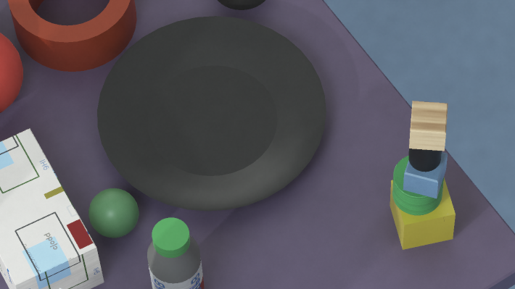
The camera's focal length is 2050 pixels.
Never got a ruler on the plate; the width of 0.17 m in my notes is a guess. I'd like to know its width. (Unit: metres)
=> About 0.2 m.
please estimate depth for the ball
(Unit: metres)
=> About 1.74 m.
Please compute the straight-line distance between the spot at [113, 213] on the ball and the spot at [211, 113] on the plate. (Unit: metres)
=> About 0.15 m.
